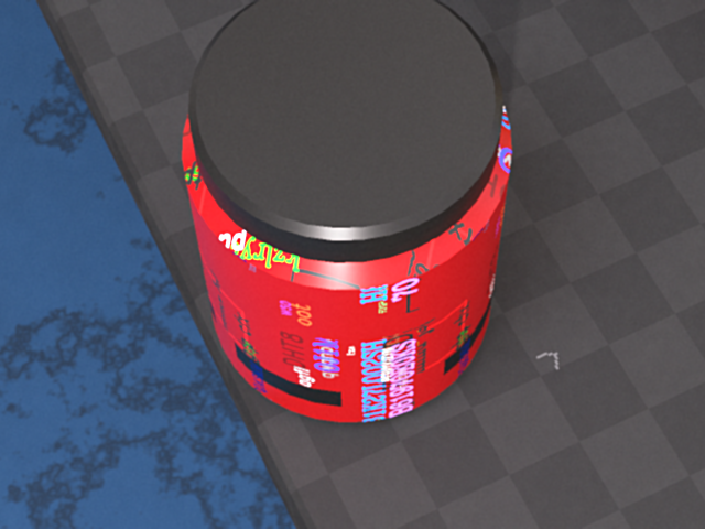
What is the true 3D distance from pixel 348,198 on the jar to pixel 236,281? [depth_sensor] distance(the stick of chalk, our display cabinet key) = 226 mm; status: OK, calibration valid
46 mm
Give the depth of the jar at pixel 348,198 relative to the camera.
377 mm
